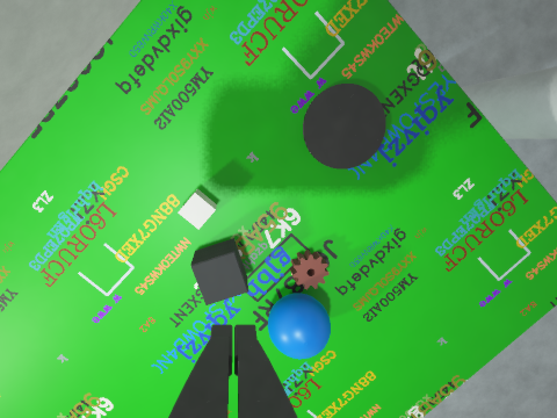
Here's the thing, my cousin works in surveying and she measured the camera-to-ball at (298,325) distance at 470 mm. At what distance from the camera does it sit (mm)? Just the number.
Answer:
470
